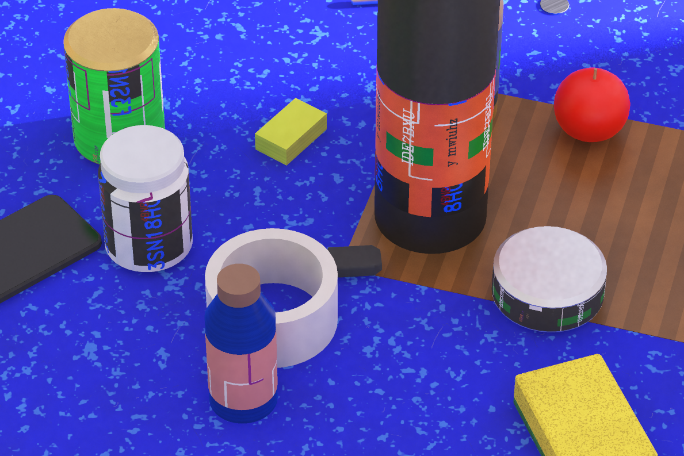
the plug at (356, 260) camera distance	181 centimeters
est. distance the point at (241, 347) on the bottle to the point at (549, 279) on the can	25 centimeters
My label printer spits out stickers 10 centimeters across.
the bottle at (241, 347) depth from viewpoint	166 centimeters
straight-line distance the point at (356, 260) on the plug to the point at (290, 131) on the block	15 centimeters
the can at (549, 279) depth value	177 centimeters
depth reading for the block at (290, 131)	191 centimeters
